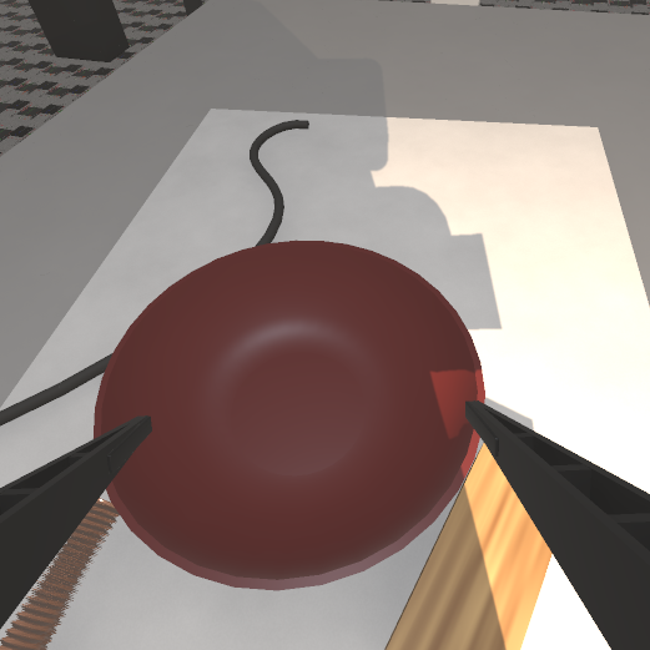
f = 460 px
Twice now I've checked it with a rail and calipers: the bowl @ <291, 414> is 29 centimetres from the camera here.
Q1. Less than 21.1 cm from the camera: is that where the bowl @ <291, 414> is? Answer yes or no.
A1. No.

